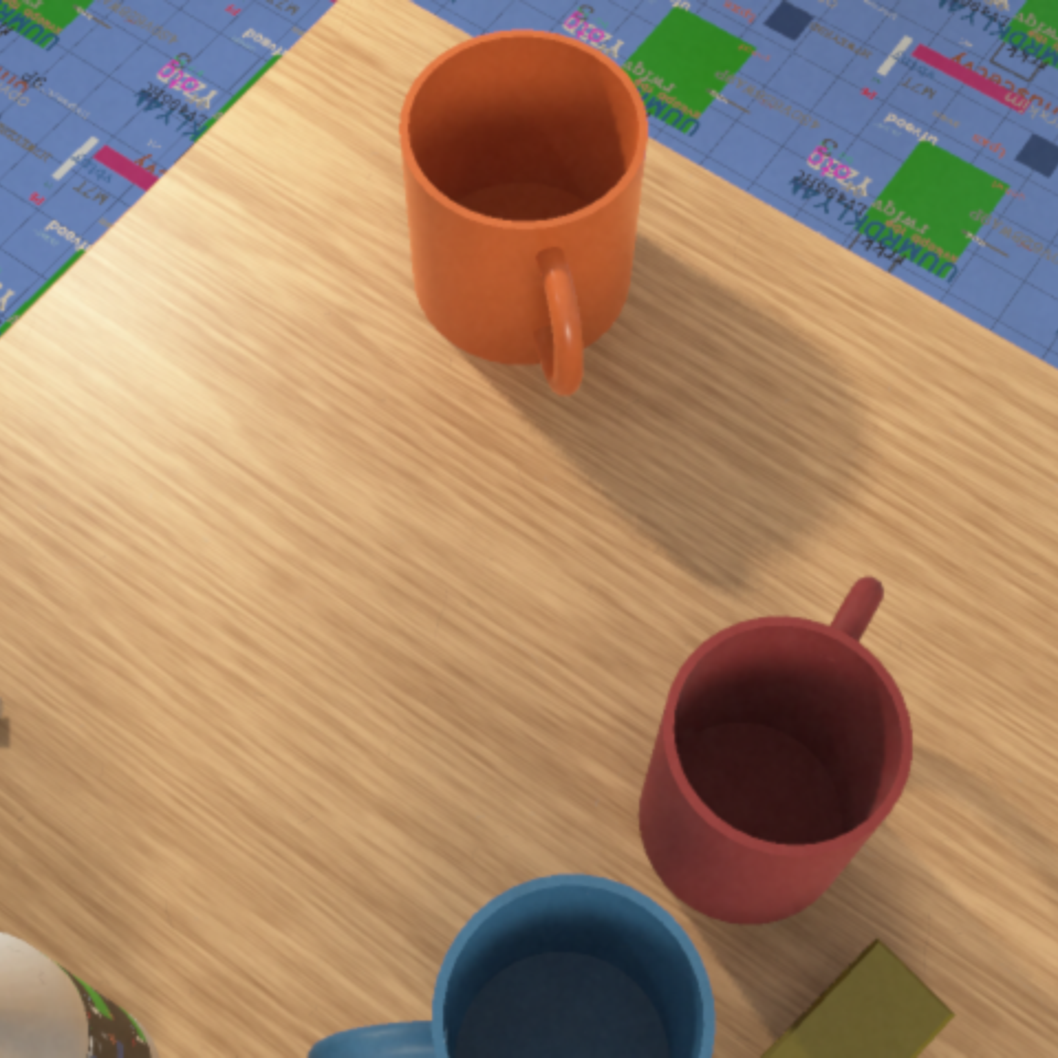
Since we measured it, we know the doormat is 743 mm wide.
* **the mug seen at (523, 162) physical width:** 80 mm
